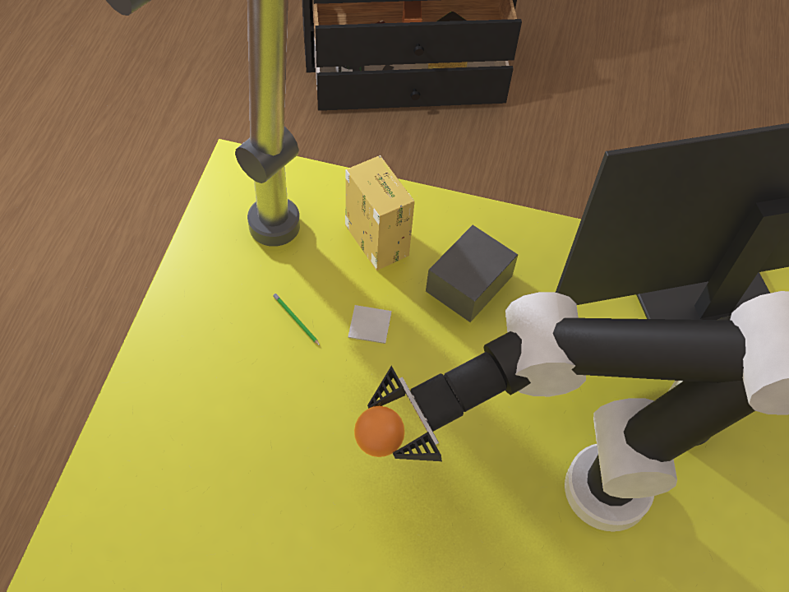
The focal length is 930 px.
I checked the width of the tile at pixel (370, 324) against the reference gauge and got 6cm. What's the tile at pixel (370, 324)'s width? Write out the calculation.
Physical span: about 6.0 cm (from the question)
There's nothing to calculate: the width is 6.0 cm.
